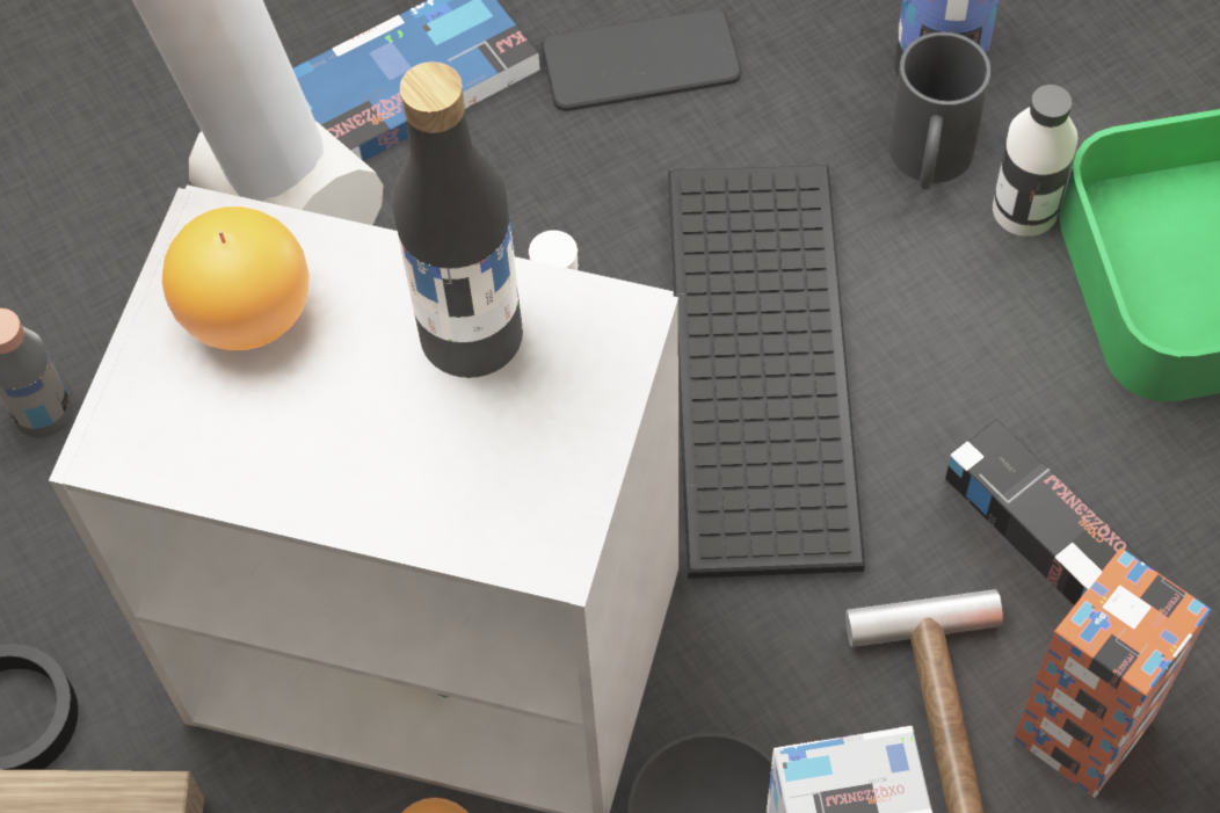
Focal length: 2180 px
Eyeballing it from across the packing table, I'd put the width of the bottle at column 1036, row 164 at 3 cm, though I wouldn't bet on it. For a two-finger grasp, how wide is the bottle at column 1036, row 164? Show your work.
Depth ≈ 167.4 cm
Opposite edges: (1004, 151), (1069, 168)
Apparent size = √((1069 - 1004)² + (168 - 151)²) = 67 px
Real size = depth · apparent size / focal length = 167.4 · 67 / 2180 = 5.1 cm
